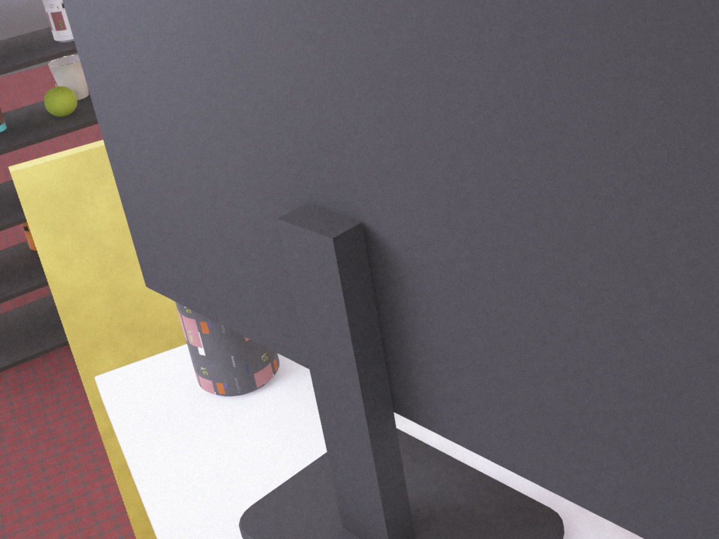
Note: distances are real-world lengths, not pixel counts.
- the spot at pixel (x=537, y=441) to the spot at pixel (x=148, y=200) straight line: 41 cm
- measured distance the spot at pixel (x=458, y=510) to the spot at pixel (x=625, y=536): 13 cm
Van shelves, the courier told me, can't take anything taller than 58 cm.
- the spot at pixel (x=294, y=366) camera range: 102 cm
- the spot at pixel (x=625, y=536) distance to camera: 75 cm
